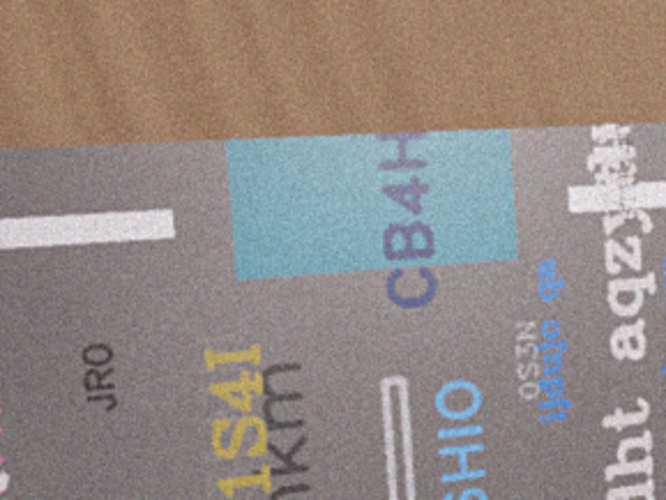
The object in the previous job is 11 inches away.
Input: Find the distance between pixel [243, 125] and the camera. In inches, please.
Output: 5.2 inches
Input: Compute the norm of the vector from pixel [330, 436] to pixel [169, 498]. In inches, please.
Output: 0.8 inches
